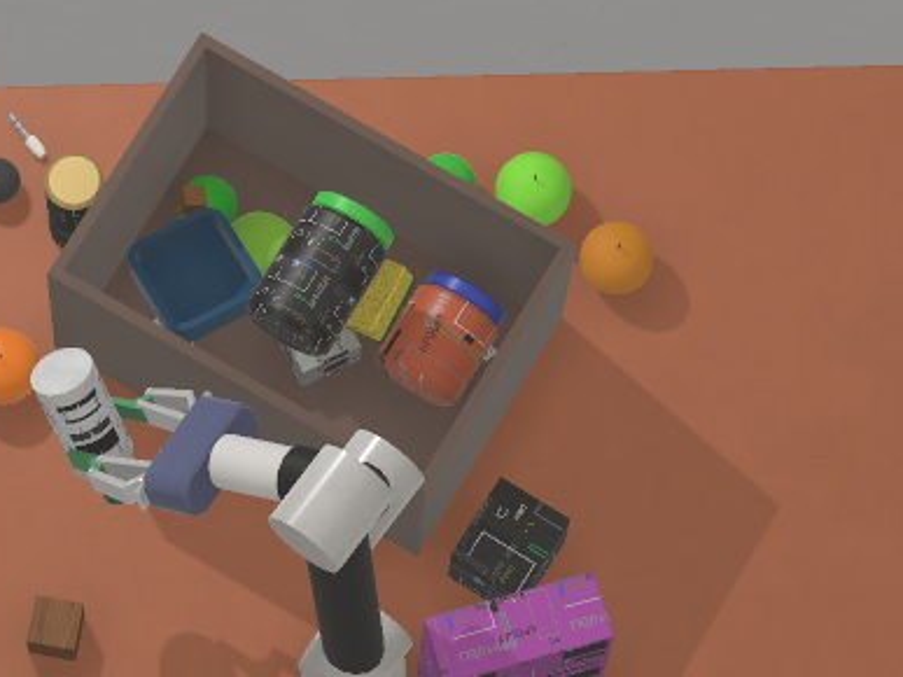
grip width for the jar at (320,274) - 0.08 meters.
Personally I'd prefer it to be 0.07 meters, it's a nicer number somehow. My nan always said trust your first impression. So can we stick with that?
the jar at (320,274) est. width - 0.08 meters.
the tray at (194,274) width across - 0.1 meters.
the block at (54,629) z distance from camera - 4.81 meters.
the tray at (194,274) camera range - 4.88 meters.
